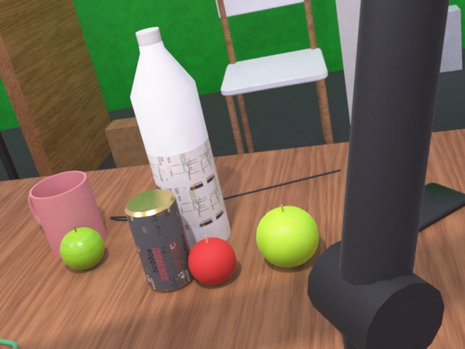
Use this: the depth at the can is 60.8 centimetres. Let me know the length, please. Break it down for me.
Distance: about 60.8 cm, as given
Opposite edges: (145, 191), (177, 289)
Span in pixels = sqrt((177 - 145)^2 + (289 - 191)^2) = 103 px
Focal length: about 560 px
Real span = distance * span in pixels / focal length = 60.8 * 103 / 560 = 11.2 cm
